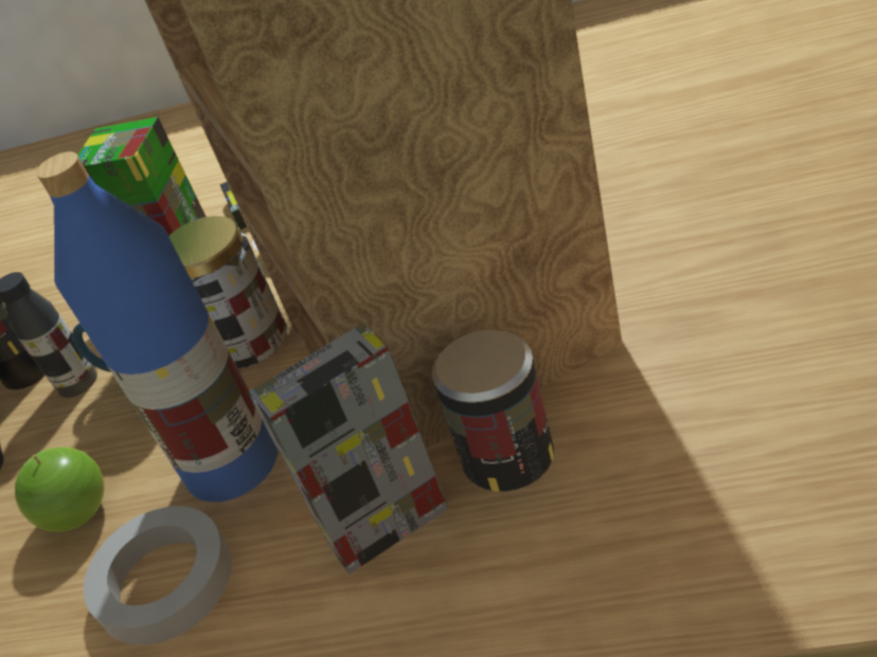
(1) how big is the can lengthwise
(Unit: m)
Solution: 0.126
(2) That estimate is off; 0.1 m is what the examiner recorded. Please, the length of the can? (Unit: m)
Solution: 0.1
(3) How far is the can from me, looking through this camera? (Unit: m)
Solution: 0.551
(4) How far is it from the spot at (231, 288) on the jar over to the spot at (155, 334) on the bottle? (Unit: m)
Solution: 0.149
